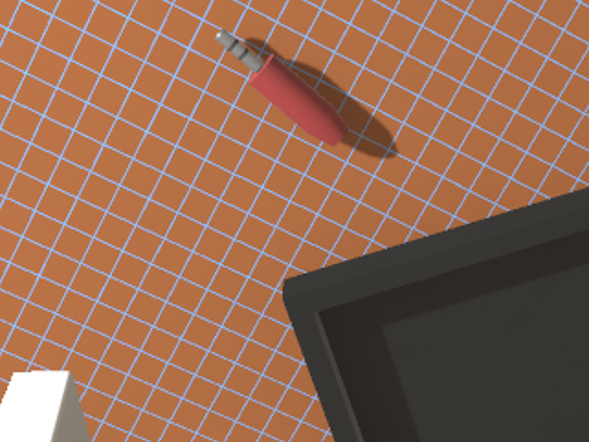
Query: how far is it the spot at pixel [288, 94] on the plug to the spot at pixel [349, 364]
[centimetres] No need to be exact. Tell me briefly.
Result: Straight line: 8 cm.
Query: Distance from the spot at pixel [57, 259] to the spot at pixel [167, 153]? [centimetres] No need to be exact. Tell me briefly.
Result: Straight line: 4 cm.
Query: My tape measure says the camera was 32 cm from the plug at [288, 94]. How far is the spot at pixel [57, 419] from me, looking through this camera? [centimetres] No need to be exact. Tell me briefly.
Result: 14 cm from the camera.
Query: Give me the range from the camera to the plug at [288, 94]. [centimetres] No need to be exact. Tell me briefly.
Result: 32 cm, as you mentioned.
